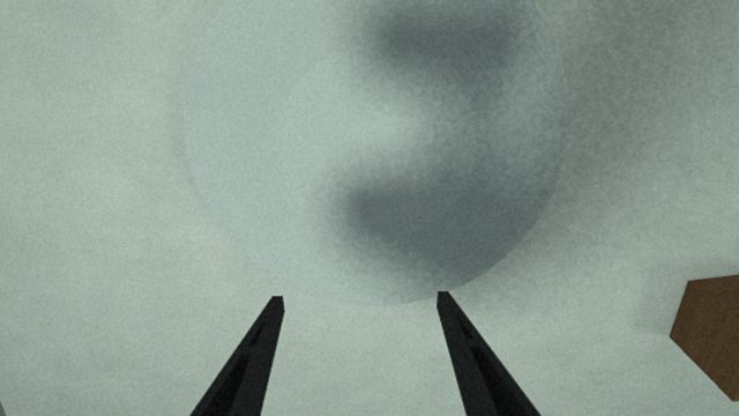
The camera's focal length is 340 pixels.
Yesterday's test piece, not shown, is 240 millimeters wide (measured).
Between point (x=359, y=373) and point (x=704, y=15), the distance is 369 millimeters.
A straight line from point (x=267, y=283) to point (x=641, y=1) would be 313 millimeters long.
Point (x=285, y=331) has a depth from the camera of 309 millimeters.
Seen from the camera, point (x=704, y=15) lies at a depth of 194 millimeters.
